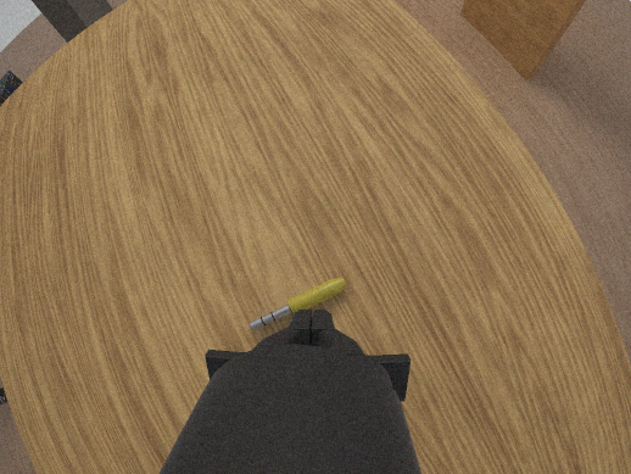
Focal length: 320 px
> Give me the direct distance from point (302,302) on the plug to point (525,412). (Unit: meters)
0.184m
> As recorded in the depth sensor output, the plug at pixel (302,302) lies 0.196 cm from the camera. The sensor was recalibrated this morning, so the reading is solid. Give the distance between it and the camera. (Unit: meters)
About 0.196m, going by the photo. Is 0.196 cm a typo?
